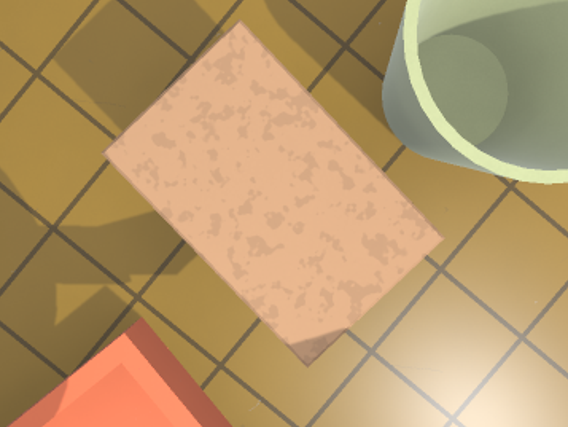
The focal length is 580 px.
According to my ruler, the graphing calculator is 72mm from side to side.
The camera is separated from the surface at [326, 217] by 141mm.
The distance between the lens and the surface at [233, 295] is 211mm.
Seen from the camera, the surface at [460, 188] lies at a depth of 211mm.
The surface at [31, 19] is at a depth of 207mm.
